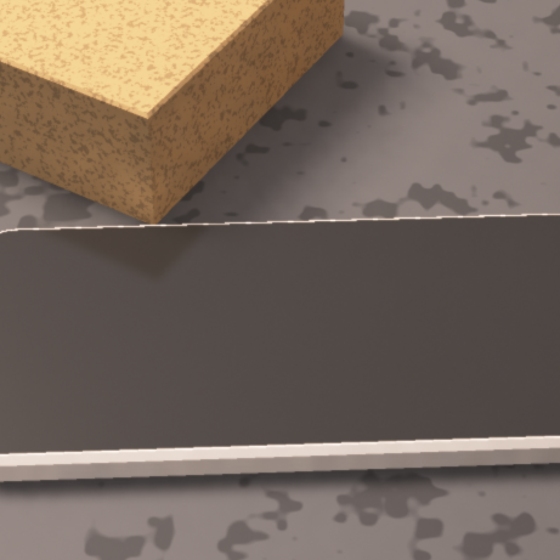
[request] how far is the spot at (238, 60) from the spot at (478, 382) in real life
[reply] It's about 110 mm.
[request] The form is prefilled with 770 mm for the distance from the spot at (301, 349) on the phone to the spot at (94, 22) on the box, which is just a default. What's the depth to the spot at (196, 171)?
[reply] Estimated at 443 mm.
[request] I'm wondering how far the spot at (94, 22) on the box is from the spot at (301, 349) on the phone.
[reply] I get 105 mm.
